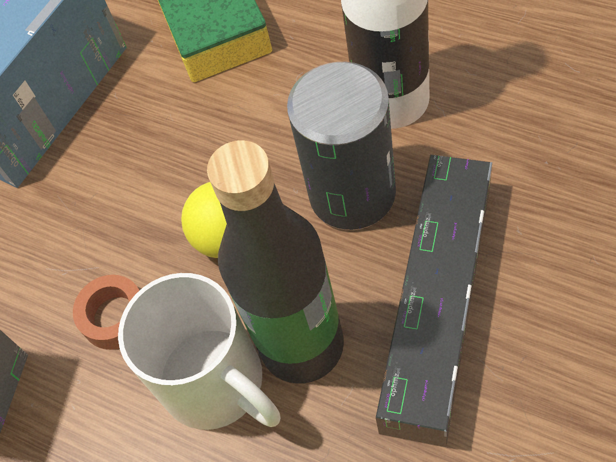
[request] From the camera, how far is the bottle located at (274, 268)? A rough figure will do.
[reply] ~48 centimetres
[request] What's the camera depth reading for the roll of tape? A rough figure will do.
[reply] ~66 centimetres
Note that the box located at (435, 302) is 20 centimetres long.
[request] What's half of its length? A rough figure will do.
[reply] 10 centimetres
